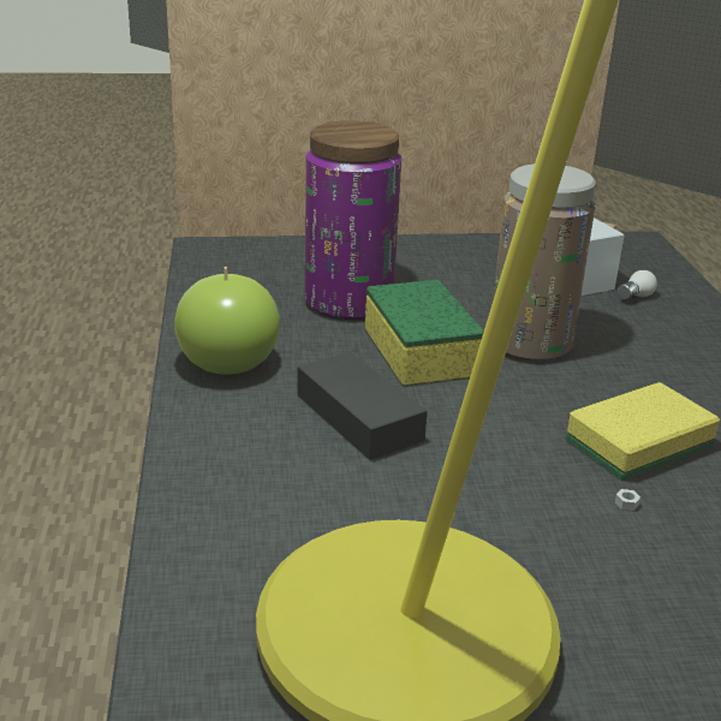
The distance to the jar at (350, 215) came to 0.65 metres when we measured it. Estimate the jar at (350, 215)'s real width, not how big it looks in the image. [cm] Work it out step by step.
Distance from the camera = 65.0 cm (as stated)
Edges: (305, 219), (397, 219)
Apparent size = 397 − 305 = 92 px
Focal length ≈ 980 px
Real size = distance from the camera × apparent size / focal length = 65.0 × 92 / 980 = 6.1 cm
